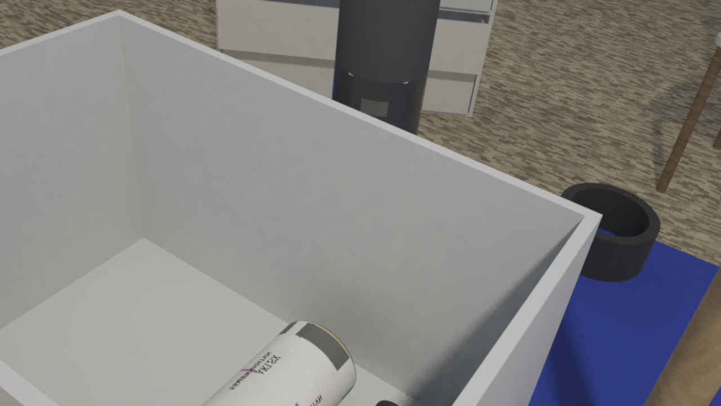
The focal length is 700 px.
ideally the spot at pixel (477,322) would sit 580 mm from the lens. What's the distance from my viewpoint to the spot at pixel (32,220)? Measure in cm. It's 53.4 centimetres away.
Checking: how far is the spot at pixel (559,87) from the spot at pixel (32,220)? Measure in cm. About 214.3 centimetres apart.
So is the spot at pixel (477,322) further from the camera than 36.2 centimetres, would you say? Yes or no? Yes.
